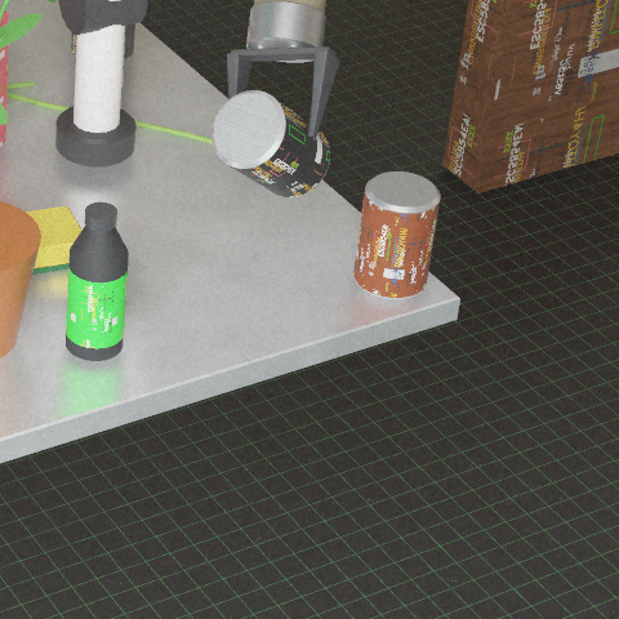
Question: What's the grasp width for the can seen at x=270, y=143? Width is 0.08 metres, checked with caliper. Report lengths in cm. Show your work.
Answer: Real span = 8.0 cm (as stated)
No estimate is needed, so the answer is 8.0 cm.
